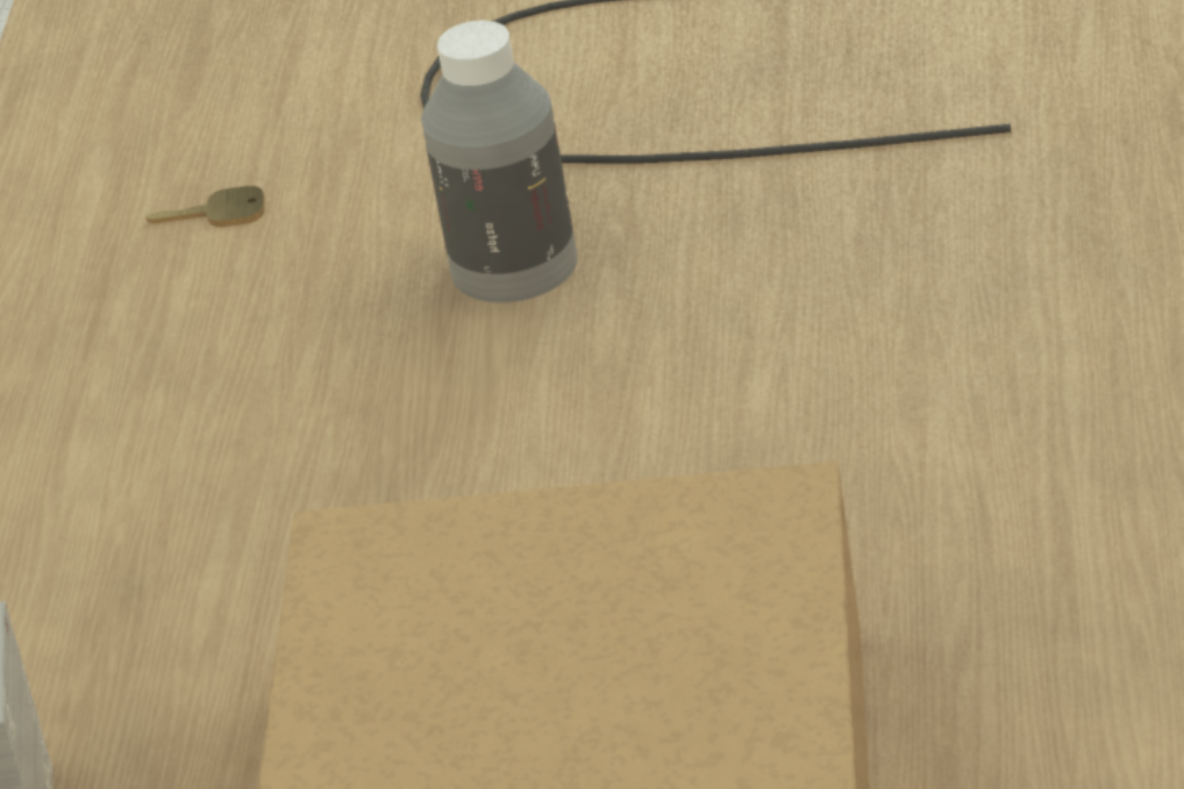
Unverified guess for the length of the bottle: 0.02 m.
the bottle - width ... 0.05 m
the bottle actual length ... 0.12 m
